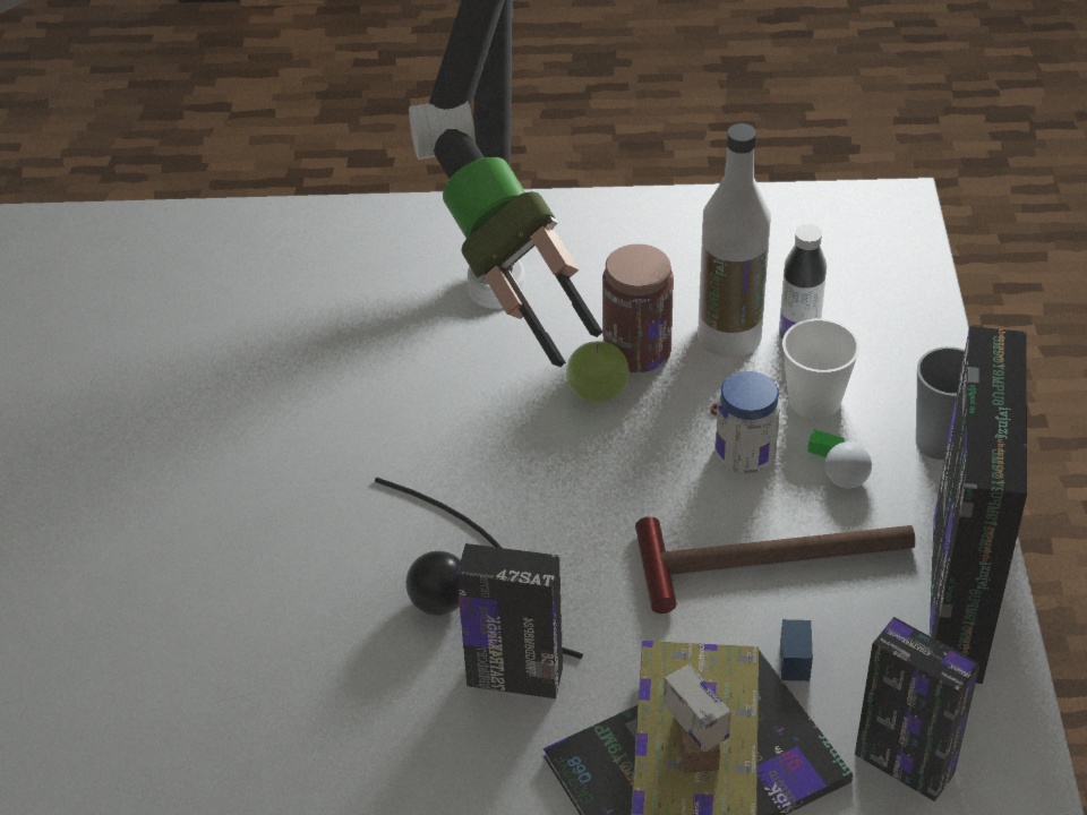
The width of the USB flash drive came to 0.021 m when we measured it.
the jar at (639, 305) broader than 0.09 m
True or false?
false
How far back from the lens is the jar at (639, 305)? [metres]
~2.15 m
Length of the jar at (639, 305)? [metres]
~0.15 m
